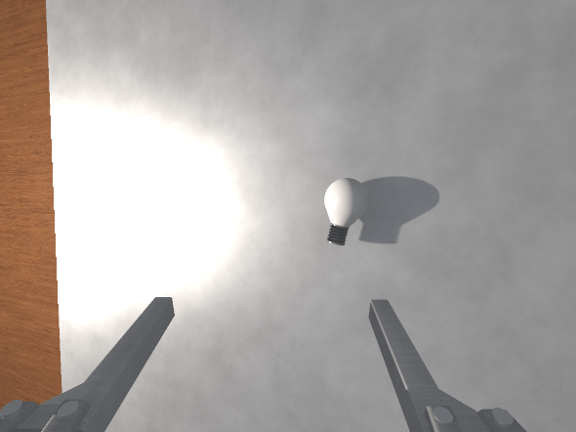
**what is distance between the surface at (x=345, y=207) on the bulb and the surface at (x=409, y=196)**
62 millimeters

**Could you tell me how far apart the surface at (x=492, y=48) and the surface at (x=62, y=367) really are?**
641 millimeters

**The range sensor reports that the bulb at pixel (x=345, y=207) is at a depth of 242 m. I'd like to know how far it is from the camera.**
I think there's been a mix-up: it looks like 242 millimeters, not 242 m.

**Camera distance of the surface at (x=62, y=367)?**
441 millimeters

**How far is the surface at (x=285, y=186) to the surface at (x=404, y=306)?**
157 millimeters

